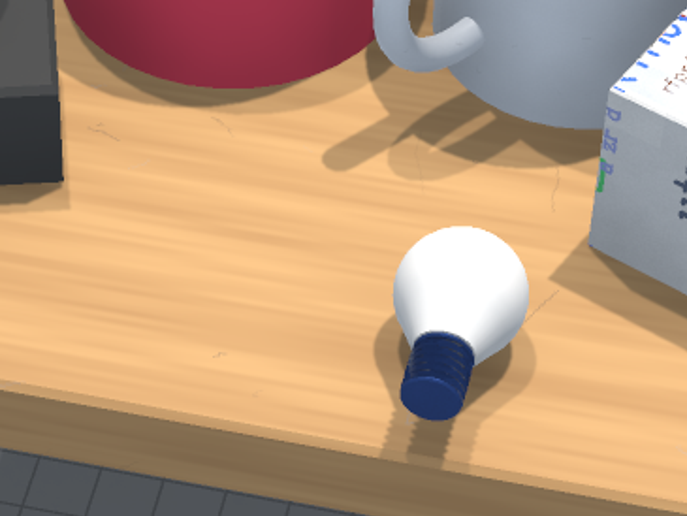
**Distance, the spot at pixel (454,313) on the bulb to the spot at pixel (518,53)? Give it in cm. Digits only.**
10.6

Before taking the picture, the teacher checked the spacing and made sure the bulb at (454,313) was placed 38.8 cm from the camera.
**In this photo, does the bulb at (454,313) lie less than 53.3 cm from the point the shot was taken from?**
Yes

